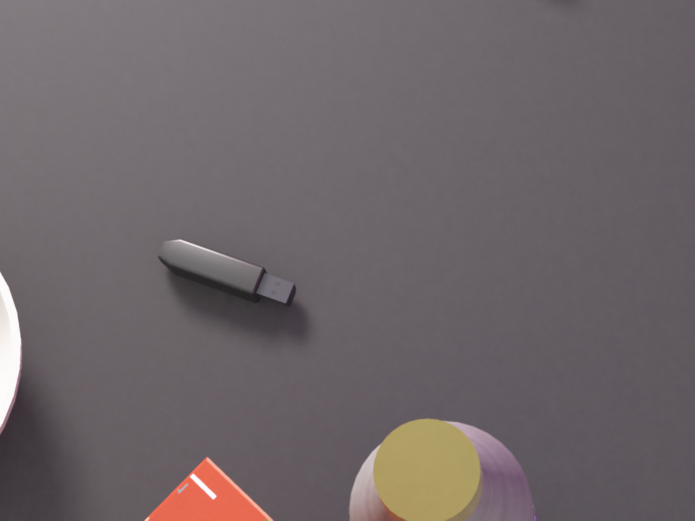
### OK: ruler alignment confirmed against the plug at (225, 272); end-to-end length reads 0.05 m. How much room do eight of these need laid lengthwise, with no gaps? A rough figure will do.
0.4 m

